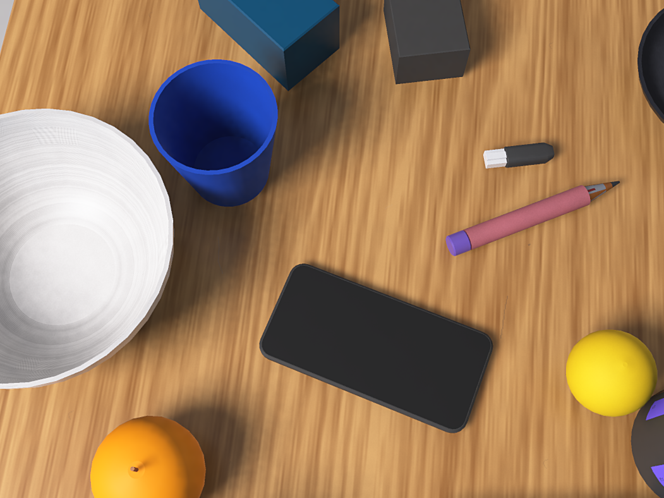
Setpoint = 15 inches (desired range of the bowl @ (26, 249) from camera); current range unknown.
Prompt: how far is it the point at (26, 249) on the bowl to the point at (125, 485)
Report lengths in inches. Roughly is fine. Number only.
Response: 8

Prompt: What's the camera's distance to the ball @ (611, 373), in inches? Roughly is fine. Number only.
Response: 20

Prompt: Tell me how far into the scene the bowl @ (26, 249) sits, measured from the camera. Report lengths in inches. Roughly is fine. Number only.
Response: 23

